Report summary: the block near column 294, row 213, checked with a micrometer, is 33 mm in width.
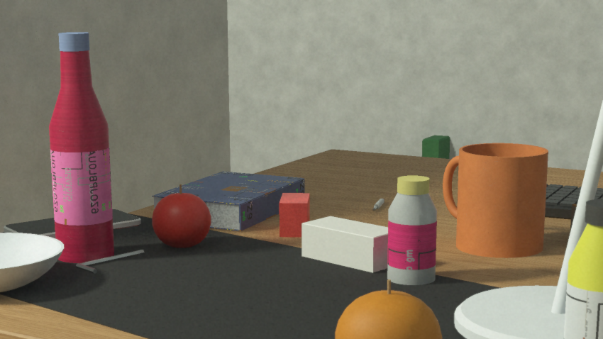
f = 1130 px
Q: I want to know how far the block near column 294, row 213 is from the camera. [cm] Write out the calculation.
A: Real span ≈ 3.3 cm (given)
Endpoints: (279, 215), (309, 215)
Apparent span = 309 - 279 = 30 px
Depth = focal length · real span / apparent span = 1130 · 3.3 / 30 = 124.3 cm
